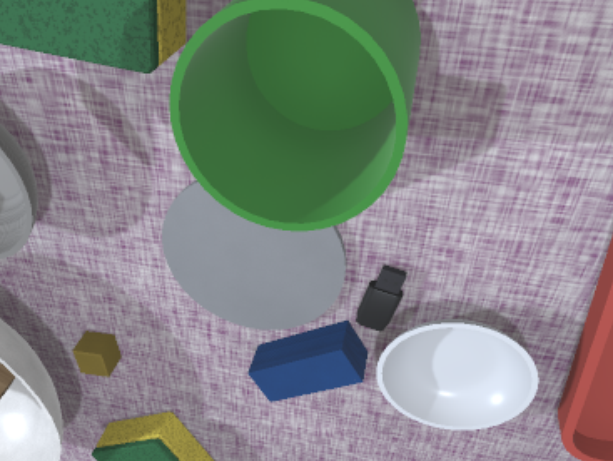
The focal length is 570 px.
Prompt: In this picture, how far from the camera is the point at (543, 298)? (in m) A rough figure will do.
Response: 0.28m

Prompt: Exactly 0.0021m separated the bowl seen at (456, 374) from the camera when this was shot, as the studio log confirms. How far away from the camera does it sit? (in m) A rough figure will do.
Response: Roughly 0.31m. The 0.0021m figure must have the wrong number or unit.

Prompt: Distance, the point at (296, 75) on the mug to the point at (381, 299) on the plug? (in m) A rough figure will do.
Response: 0.12m

